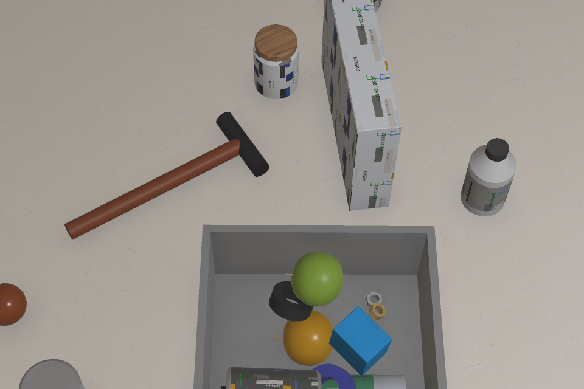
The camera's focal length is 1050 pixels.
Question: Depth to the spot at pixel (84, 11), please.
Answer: Maybe 1.71 m.

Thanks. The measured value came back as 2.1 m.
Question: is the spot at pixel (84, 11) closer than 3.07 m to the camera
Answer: Yes

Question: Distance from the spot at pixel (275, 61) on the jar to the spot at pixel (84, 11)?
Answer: Straight line: 0.46 m.

